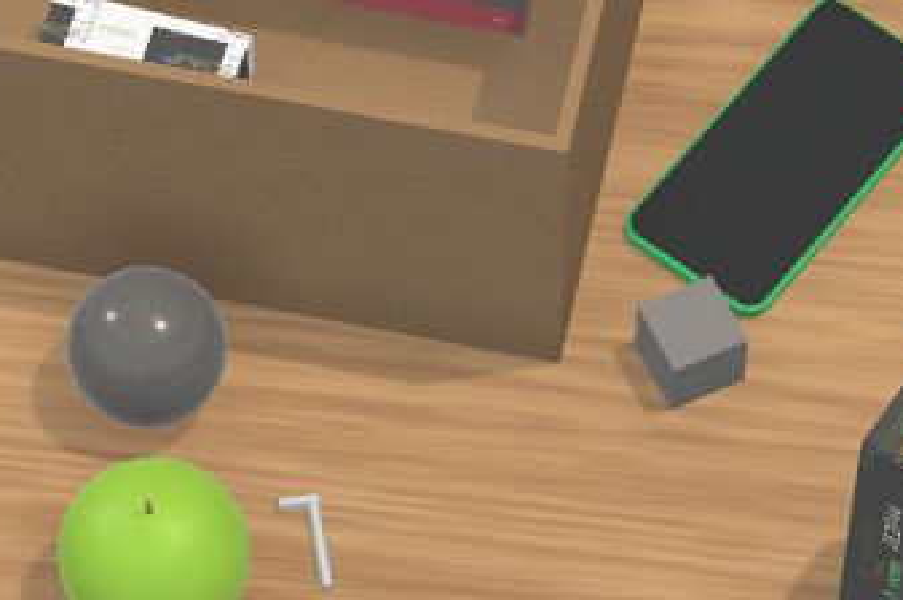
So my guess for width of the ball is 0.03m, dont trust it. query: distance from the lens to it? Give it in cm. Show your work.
Actual size ≈ 6.4 cm
Endpoints: (68, 346), (226, 346)
Size in the image = 226 - 68 = 158 px
Focal length ≈ 5170 px
Distance = focal length × actual size / size in the image = 5170 × 6.4 / 158 = 209.4 cm
